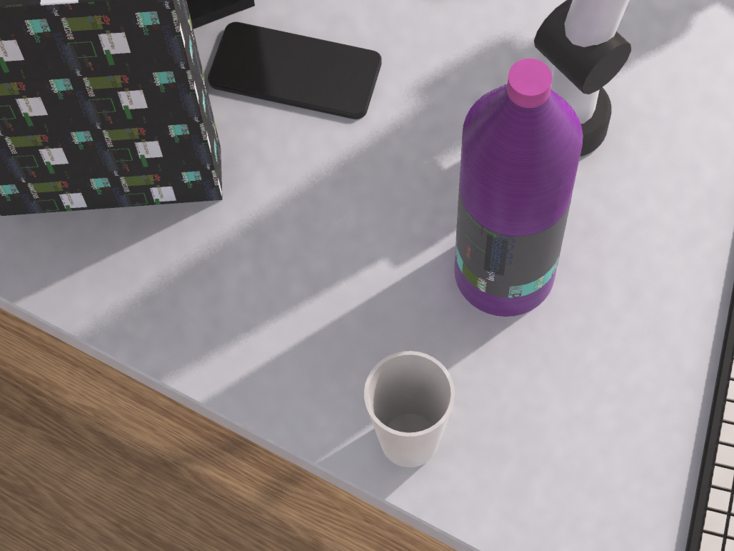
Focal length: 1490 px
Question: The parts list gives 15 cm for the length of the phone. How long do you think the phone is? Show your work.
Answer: Actual size = 15.0 cm (your figure)
There's nothing to calculate: the length is 15.0 cm.
